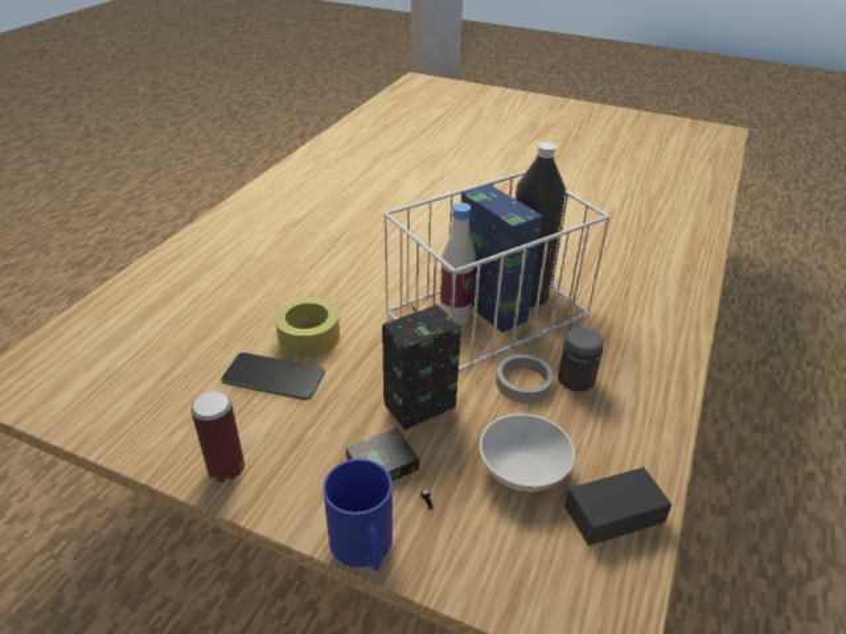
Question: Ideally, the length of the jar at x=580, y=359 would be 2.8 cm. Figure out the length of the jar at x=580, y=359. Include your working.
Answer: Distance from the camera ~ 110.4 cm
Endpoints: (574, 390), (586, 328)
Size in the image = sqrt((586 - 574)**2 + (390 - 328)**2) = 63 px
Focal length ~ 680 px
Real size = distance from the camera * size in the image / focal length = 110.4 * 63 / 680 = 10.2 cm
